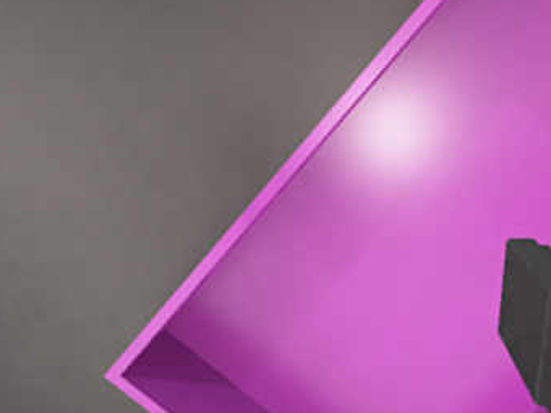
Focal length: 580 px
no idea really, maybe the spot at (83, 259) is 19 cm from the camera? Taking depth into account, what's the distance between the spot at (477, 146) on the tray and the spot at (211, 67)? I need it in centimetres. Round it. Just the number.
9

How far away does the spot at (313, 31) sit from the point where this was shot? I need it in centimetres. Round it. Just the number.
18

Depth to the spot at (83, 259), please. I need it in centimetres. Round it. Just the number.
21

